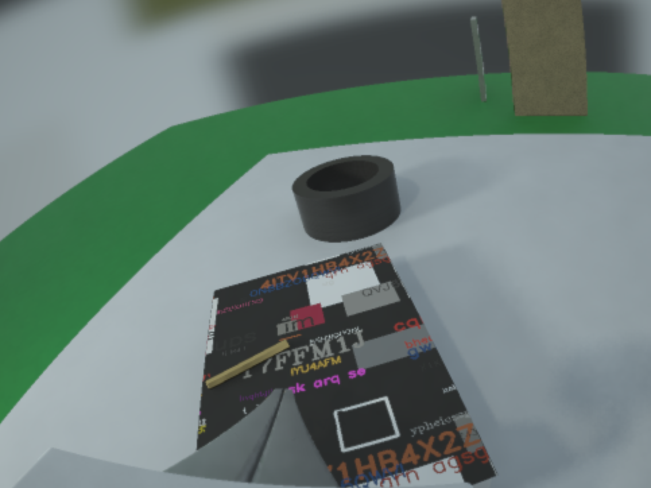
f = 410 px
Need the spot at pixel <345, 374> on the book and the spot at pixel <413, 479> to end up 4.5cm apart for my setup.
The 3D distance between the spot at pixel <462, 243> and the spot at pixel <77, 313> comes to 185.2cm.
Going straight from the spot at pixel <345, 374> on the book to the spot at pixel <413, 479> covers 7.3cm.
